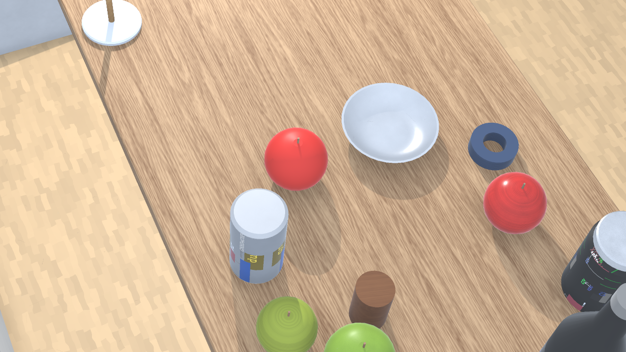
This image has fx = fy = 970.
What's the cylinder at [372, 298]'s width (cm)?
4.5 cm
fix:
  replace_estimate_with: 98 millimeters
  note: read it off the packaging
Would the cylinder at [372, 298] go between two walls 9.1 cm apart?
nope
